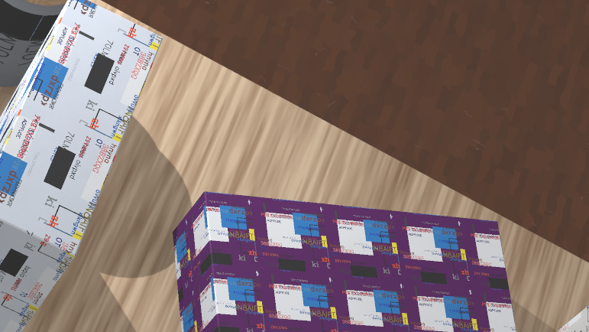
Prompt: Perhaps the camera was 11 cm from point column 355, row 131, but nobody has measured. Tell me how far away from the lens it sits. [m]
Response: About 2.538 m from the camera.

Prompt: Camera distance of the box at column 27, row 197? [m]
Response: Depth: 1.17 m.

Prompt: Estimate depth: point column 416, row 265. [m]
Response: 1.444 m from the camera.

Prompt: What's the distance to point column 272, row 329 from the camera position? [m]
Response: 1.373 m or so.

